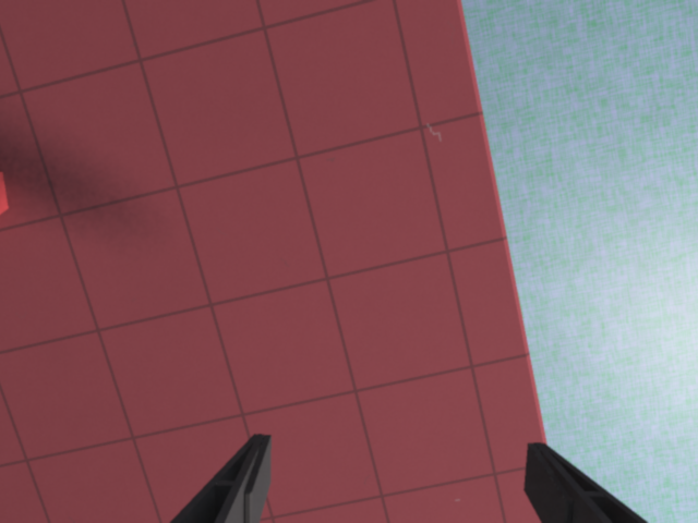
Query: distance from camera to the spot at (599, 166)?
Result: 91.2 cm
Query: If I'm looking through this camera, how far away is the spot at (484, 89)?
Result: 90.1 cm
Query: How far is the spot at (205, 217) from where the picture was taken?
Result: 22.3 cm
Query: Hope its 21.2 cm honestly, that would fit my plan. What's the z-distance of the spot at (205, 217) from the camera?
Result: 22.3 cm
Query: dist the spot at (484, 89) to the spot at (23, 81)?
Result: 79.9 cm
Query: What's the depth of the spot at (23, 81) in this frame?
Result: 21.7 cm
